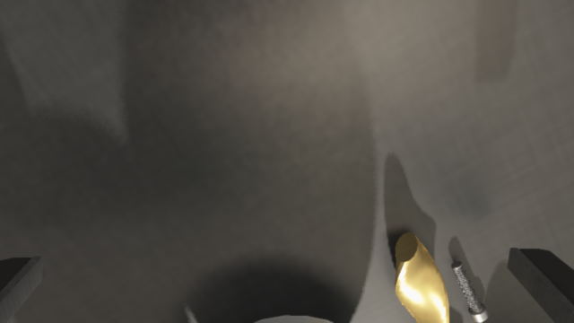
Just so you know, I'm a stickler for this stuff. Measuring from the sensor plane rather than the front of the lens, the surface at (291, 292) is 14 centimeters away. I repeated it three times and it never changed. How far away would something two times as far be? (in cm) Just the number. 28
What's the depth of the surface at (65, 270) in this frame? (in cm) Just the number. 13.3
